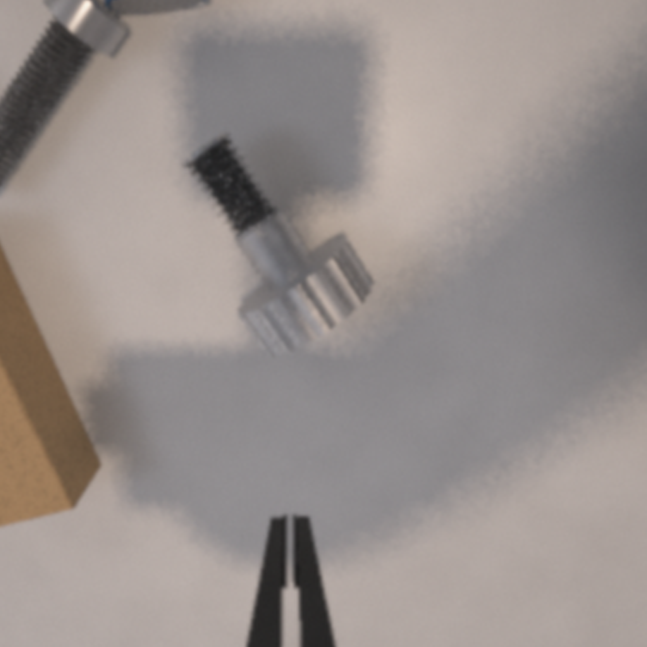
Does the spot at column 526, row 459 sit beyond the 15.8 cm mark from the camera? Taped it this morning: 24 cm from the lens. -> Yep.
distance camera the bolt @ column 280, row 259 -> In camera coordinates, the bolt @ column 280, row 259 has a depth of 18.3 cm.
